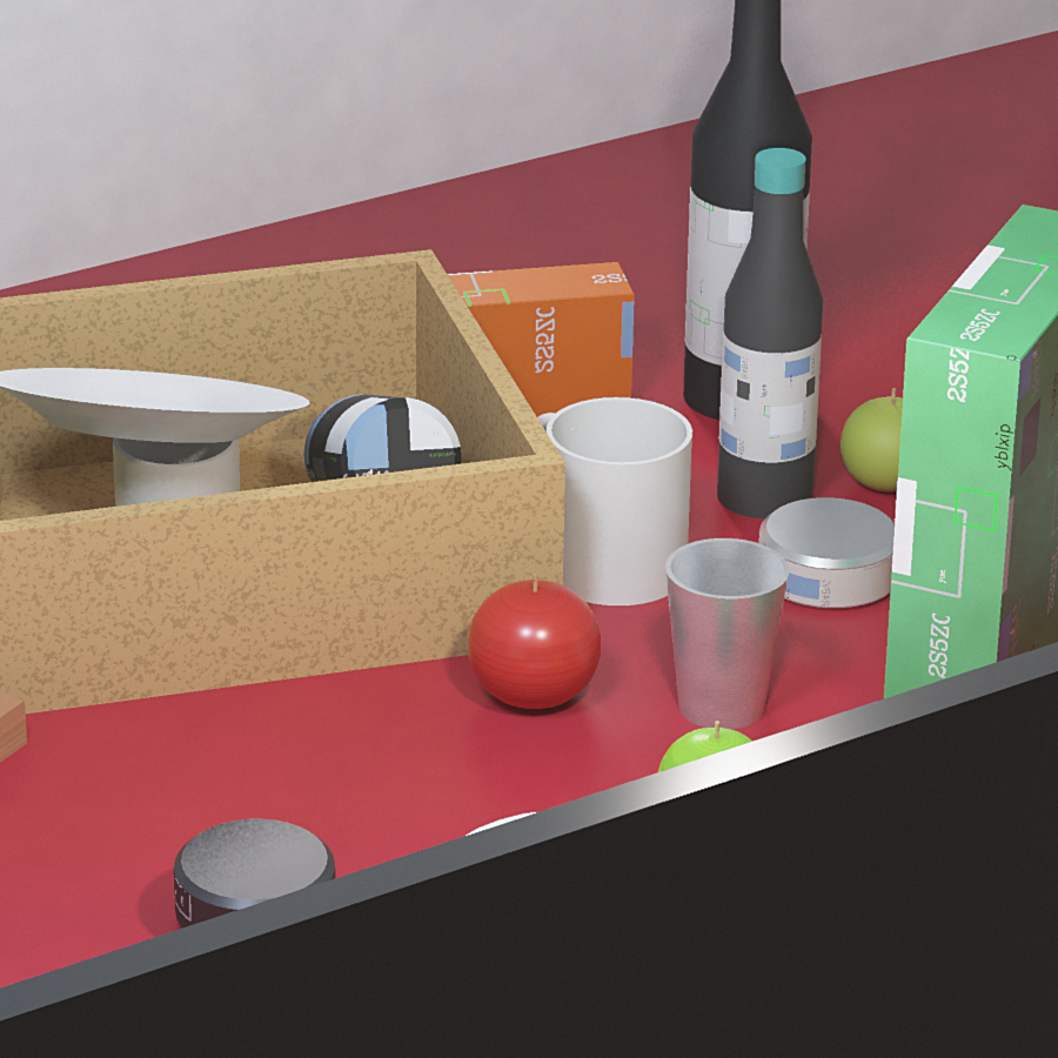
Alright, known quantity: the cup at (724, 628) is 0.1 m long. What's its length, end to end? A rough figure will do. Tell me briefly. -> It's 0.1 m.
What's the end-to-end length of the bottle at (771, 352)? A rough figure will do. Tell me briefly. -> 0.2 m end to end.
